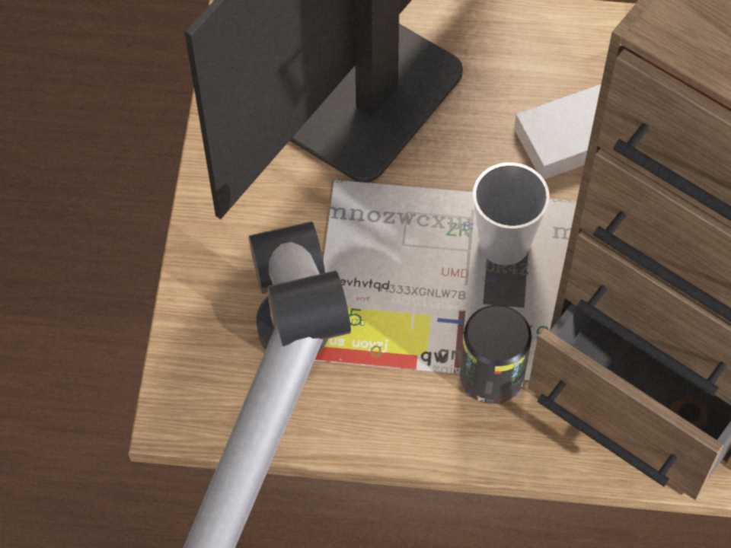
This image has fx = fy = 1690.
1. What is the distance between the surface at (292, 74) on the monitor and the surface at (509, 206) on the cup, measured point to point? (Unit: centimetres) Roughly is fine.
Looks like 32cm.
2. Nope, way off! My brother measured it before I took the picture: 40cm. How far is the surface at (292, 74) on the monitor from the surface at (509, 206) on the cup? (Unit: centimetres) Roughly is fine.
That's given as 40cm.
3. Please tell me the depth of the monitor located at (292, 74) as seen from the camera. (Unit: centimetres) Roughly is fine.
Depth: 237cm.
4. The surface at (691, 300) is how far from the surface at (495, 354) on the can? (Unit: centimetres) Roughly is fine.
I get 33cm.
